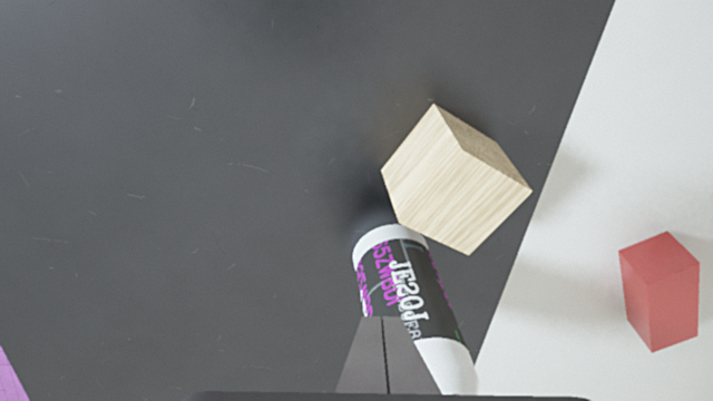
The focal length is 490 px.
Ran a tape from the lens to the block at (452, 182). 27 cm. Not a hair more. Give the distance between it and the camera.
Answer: 27 cm
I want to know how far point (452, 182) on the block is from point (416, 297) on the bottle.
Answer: 7.8 cm
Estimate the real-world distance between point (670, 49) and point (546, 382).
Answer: 36 cm
